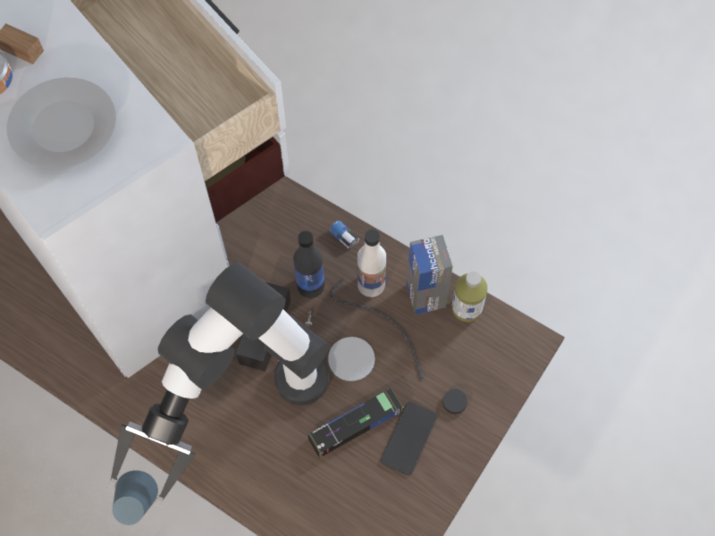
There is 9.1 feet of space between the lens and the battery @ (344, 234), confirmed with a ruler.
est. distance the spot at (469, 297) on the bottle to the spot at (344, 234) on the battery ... 1.3 feet
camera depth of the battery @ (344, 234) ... 9.1 feet
